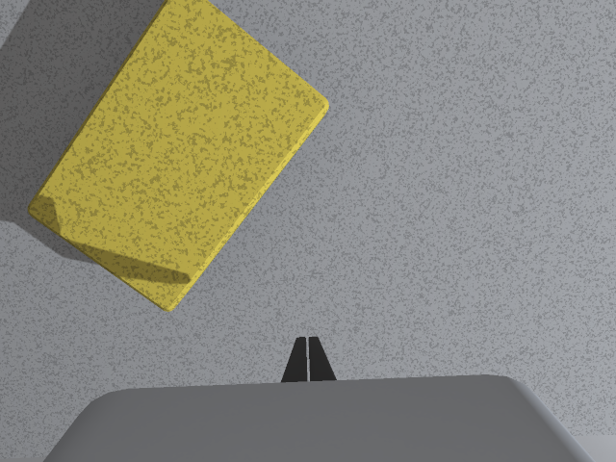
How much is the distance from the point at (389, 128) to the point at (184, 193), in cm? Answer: 10.2 cm
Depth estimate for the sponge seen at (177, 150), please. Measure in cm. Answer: 17.6 cm
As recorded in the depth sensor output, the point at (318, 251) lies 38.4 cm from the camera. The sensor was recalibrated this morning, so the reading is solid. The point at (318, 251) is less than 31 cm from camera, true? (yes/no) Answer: no
